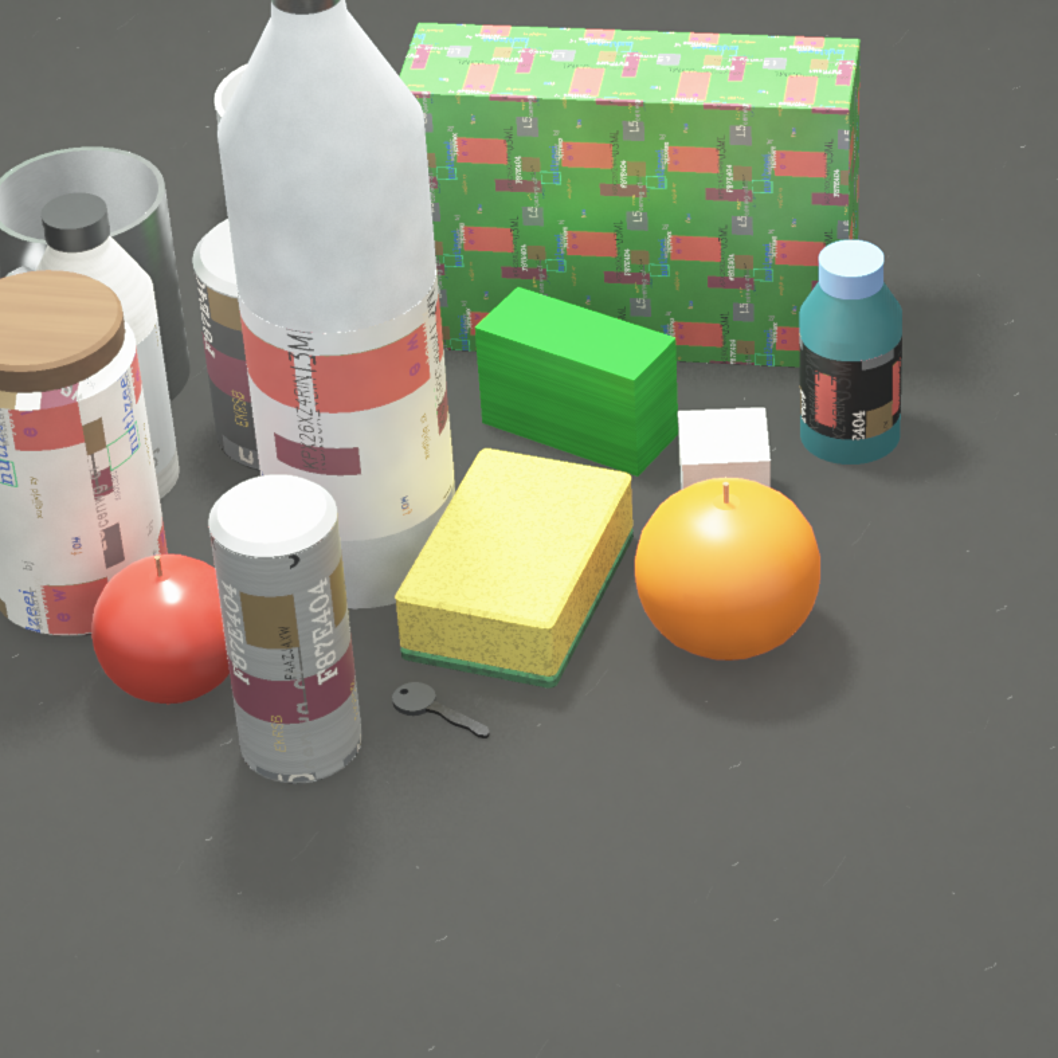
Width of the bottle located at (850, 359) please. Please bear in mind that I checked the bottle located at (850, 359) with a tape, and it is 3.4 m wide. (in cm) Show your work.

3.4 m can't be right, so I'll go by the picture.
Depth ≈ 162.2 cm
Edge pixels: (800, 352), (901, 352)
Apparent size = 901 - 800 = 101 px
Focal length ≈ 3460 px
True size = depth · apparent size / focal length = 162.2 · 101 / 3460 = 4.7 cm
